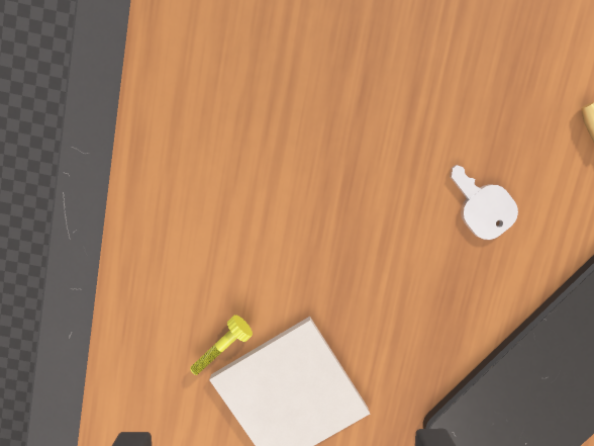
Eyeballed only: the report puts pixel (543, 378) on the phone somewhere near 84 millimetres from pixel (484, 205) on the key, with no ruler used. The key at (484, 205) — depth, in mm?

218

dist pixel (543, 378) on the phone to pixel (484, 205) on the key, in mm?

102

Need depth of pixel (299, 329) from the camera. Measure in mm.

223

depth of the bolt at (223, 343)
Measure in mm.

219

